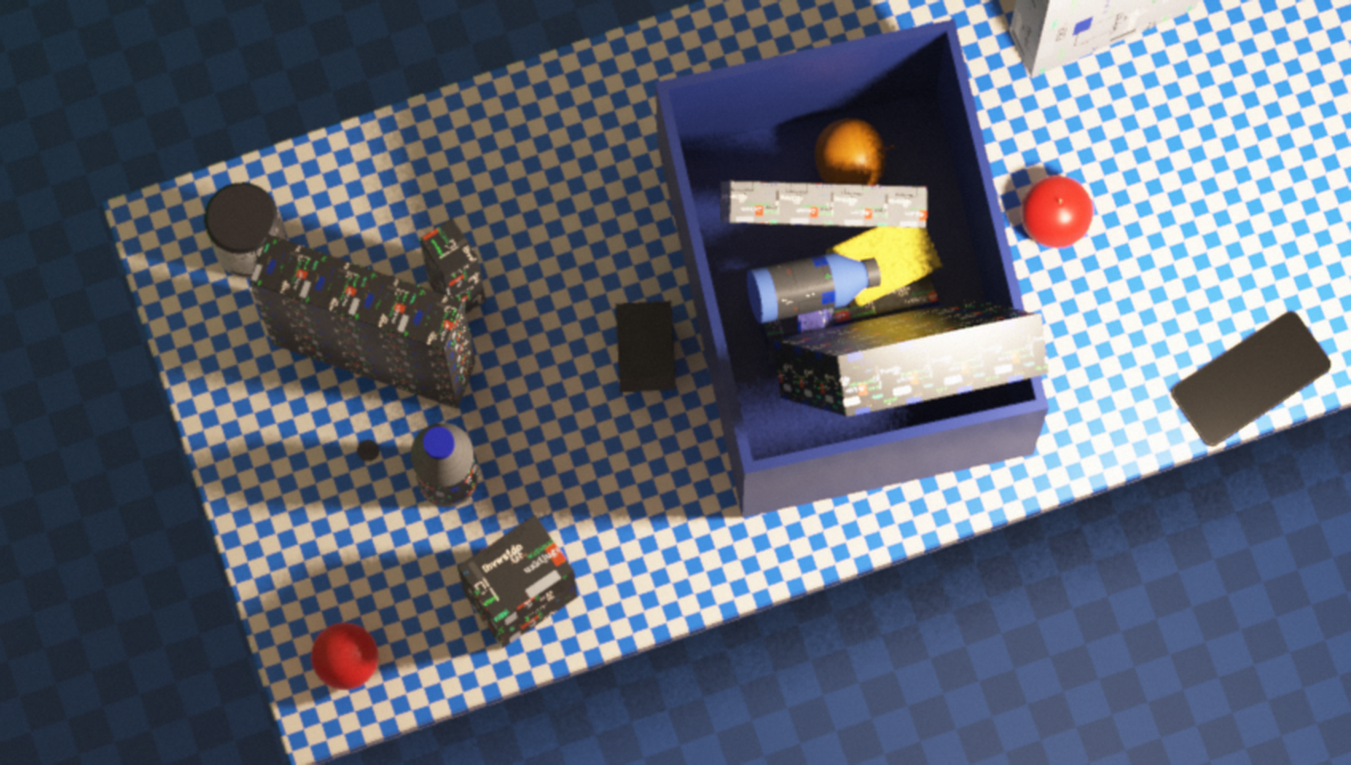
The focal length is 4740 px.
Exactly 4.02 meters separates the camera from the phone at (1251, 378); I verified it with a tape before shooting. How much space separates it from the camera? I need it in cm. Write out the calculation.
Distance = 402.0 cm (from the question)
So the depth is 402.0 cm.
